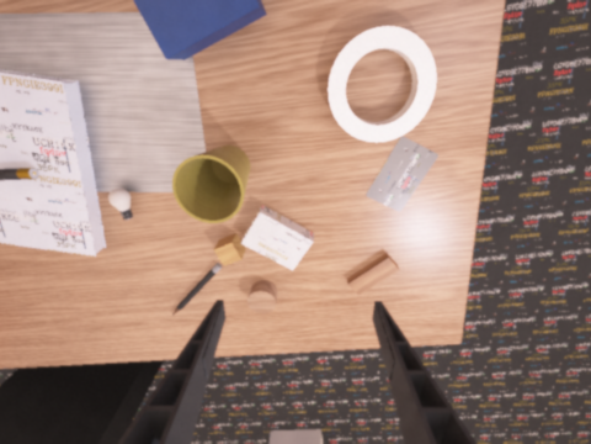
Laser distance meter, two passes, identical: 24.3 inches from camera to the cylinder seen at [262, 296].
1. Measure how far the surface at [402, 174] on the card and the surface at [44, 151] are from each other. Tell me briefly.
Straight line: 23.1 inches.
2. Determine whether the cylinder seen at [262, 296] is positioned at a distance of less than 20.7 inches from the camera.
No.
